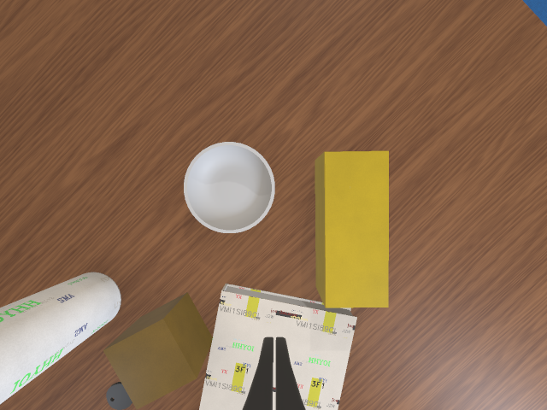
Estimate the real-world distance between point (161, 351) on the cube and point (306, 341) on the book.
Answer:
About 123 mm
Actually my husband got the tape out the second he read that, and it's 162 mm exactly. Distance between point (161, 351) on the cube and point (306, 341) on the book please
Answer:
162 mm
